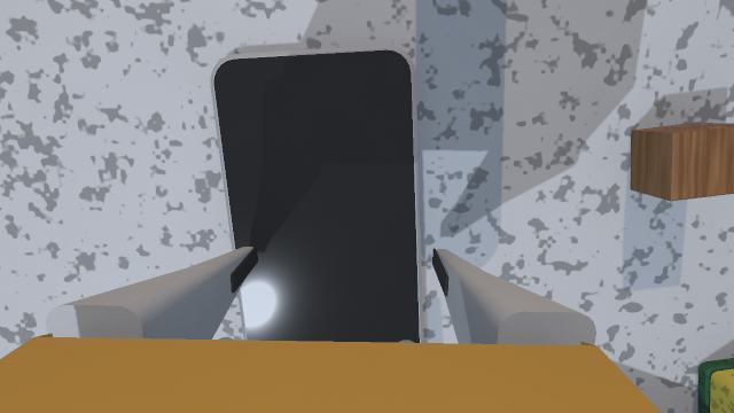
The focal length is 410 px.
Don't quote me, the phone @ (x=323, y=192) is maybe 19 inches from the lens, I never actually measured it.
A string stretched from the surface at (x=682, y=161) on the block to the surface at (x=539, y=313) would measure 4 inches.
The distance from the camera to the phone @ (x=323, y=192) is 6 inches.
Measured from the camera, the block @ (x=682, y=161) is 6 inches away.
